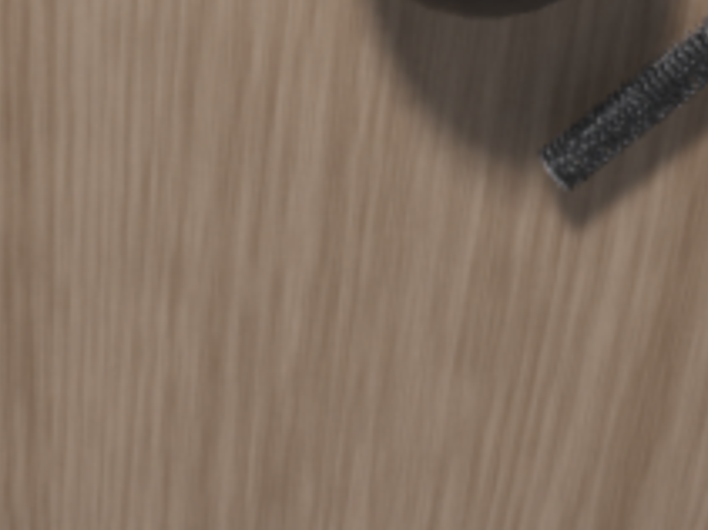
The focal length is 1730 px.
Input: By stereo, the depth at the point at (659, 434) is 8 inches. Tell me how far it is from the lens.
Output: 8 inches, going by the figure you gave.
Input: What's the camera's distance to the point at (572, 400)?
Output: Depth: 8 inches.
